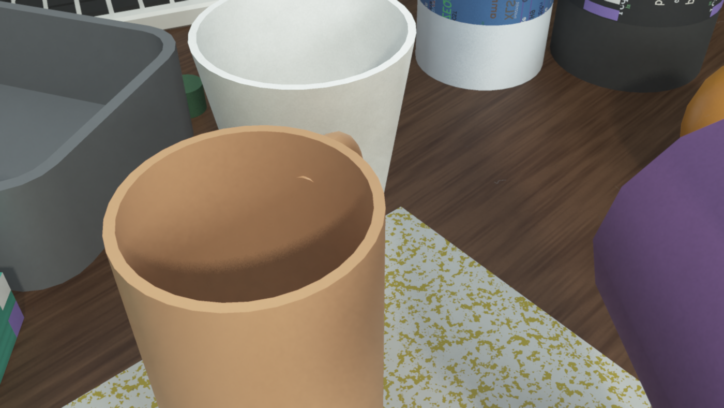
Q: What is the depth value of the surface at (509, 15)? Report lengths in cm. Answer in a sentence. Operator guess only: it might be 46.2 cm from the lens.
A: It's about 38.5cm away.
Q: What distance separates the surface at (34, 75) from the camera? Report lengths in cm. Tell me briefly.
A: 40.6cm or so.
